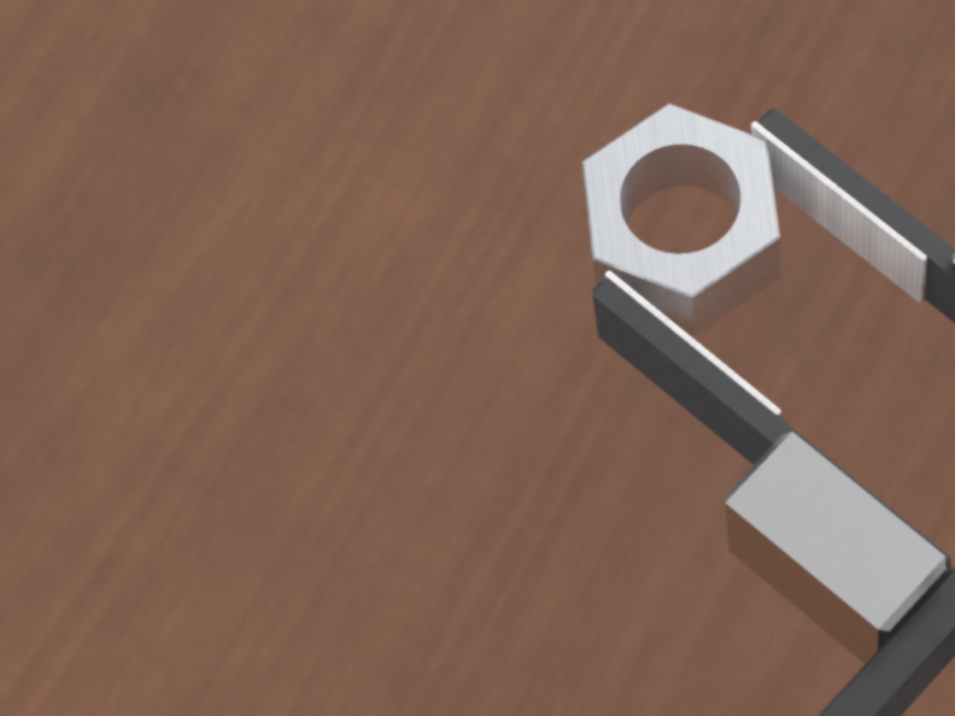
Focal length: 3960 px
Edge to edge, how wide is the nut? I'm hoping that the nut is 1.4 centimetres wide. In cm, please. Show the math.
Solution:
Depth ≈ 54.0 cm
Edge pixels: (590, 232), (774, 207)
Span in pixels = √((774 − 590)² + (232 − 207)²) = 186 px
Real span = depth × span in pixels / focal length = 54.0 × 186 / 3960 = 2.5 cm
